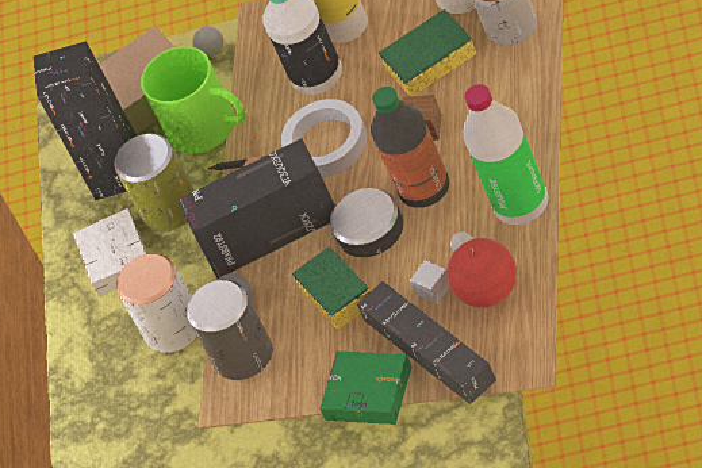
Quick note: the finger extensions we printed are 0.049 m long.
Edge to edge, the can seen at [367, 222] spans 0.08 m.
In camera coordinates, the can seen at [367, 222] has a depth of 4.13 m.
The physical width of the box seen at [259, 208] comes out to 0.11 m.
